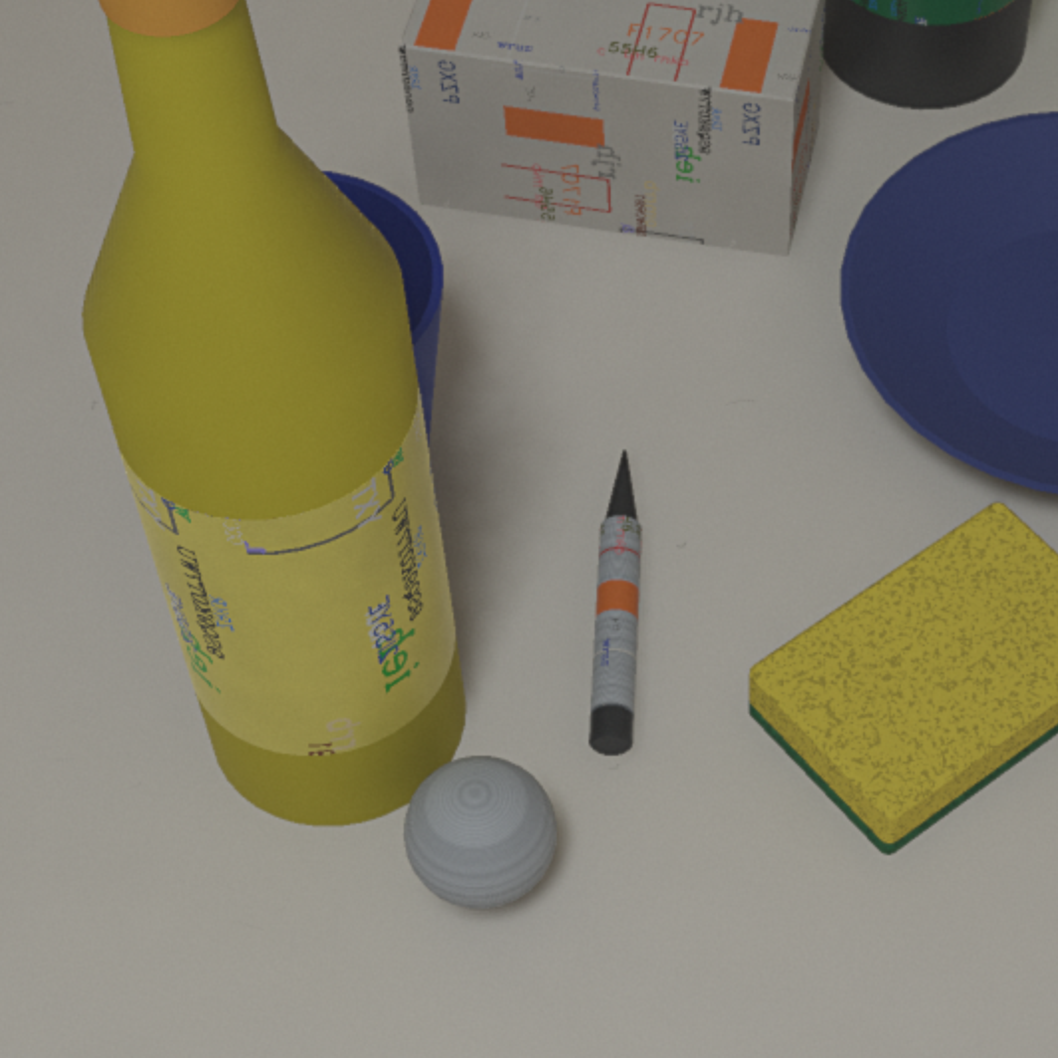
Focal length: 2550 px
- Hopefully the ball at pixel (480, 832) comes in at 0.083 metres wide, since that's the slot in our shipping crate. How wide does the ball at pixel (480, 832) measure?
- 0.041 metres.
